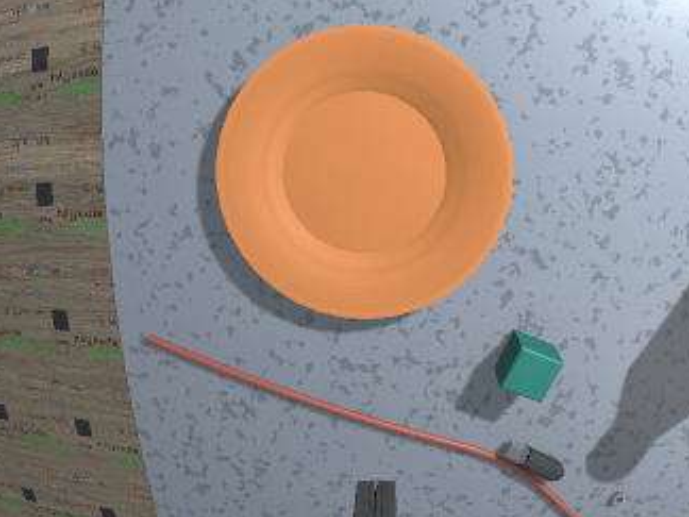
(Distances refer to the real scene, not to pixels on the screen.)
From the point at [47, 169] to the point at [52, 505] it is 1222 millimeters.
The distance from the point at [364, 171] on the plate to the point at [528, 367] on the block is 143 millimeters.
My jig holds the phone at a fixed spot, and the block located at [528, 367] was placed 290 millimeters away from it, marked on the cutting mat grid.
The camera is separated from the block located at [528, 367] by 290 millimeters.
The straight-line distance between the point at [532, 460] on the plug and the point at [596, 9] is 281 millimeters.
